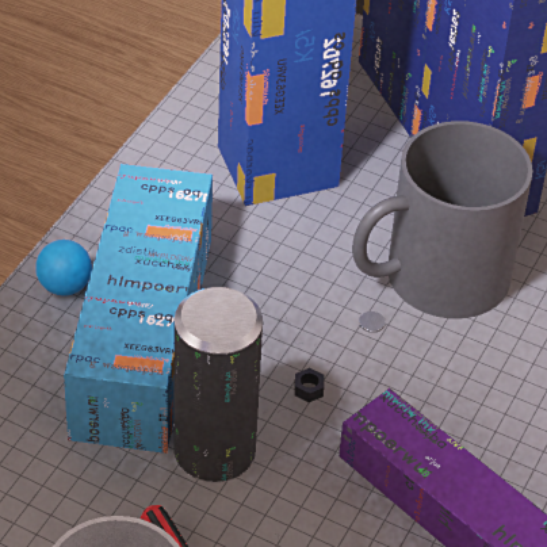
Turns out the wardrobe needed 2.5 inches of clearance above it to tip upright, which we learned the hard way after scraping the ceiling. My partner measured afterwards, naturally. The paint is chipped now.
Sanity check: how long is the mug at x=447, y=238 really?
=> Probably 5.4 inches.
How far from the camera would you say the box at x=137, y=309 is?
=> The box at x=137, y=309 sits about 45.5 inches away.
